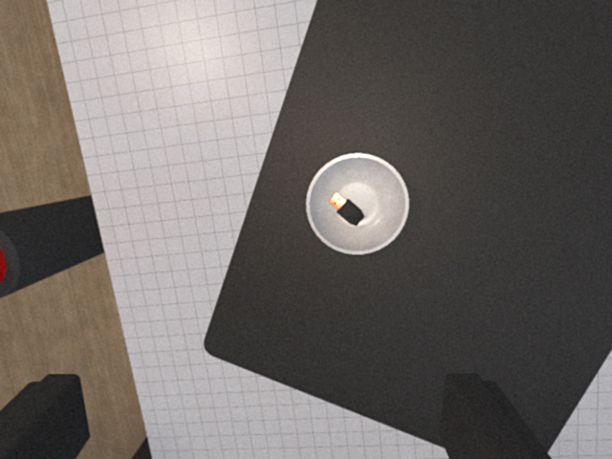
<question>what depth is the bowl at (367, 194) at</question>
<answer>14.7 inches</answer>
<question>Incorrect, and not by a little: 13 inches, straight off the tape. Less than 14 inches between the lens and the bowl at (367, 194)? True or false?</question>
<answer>true</answer>
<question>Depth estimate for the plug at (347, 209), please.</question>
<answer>12.8 inches</answer>
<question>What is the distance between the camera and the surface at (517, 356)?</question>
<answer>13.7 inches</answer>
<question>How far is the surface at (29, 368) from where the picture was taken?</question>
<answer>52.5 inches</answer>
